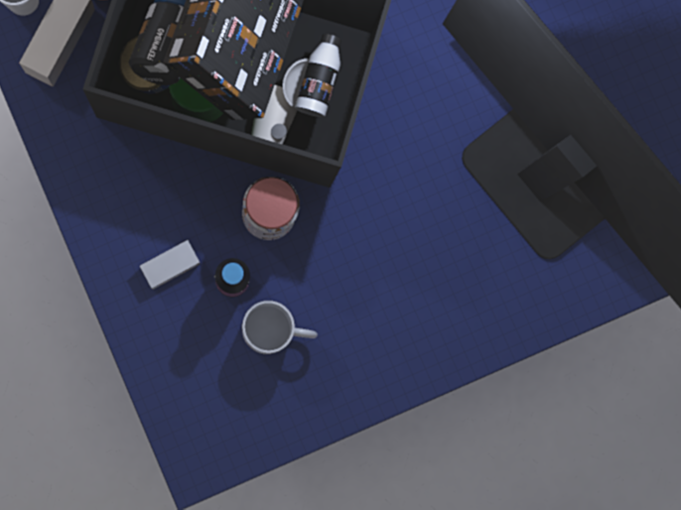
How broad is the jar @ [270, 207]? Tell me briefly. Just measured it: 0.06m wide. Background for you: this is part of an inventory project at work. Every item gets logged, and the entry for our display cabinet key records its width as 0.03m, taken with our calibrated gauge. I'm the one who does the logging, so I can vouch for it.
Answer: Based on your figure, 0.06m.
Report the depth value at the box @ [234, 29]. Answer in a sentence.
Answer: The depth is 1.51m.
